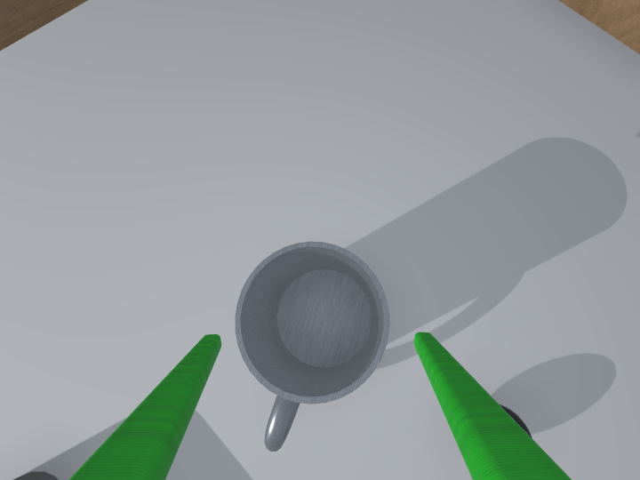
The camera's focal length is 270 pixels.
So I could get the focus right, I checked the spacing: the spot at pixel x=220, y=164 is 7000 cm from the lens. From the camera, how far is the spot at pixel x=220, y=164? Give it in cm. That 7000 cm doesn't fit this picture. I'd estimate 27 cm.
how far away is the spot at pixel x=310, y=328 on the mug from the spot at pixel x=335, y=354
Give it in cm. 3 cm
